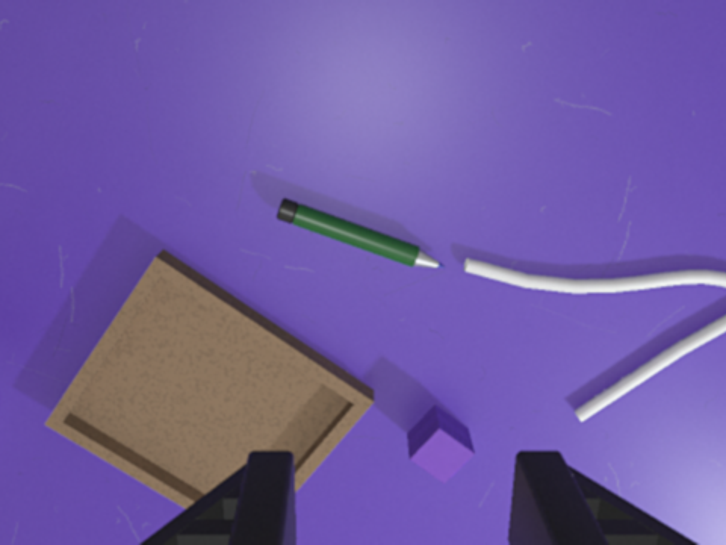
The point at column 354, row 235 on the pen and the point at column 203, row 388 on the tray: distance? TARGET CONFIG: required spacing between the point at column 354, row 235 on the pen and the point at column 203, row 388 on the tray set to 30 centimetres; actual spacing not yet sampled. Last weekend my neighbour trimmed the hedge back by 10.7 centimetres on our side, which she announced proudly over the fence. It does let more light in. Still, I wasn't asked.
11.9 centimetres.

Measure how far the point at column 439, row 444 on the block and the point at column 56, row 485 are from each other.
22.2 centimetres.

